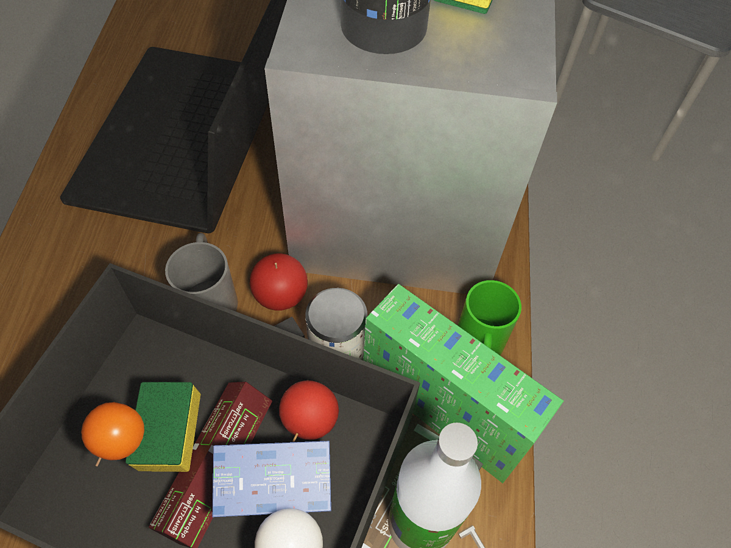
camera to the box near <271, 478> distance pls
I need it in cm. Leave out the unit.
68.6
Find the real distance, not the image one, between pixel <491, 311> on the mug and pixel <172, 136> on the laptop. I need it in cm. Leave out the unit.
57.5
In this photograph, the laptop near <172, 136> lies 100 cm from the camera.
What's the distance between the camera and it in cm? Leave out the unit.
100
